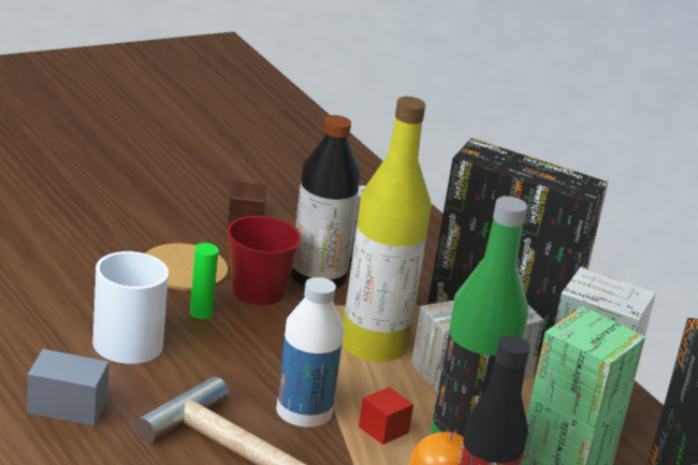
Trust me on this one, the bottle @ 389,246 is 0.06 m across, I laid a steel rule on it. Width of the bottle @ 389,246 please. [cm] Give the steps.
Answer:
Physical size = 6.0 cm (given)
So the width is 6.0 cm.
